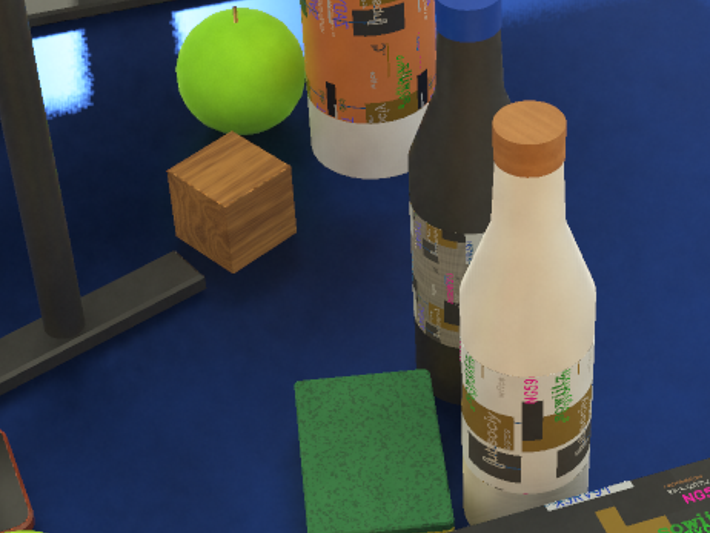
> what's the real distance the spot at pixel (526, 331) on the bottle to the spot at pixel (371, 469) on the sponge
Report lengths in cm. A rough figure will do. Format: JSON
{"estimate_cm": 13}
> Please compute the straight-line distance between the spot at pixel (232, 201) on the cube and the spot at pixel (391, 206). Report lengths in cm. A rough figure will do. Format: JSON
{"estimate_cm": 11}
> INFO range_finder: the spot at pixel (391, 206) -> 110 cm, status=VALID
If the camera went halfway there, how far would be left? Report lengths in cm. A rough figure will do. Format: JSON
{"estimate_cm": 55}
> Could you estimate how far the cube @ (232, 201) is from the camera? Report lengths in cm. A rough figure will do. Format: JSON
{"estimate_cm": 104}
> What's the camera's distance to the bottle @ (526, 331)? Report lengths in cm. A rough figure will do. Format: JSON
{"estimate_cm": 82}
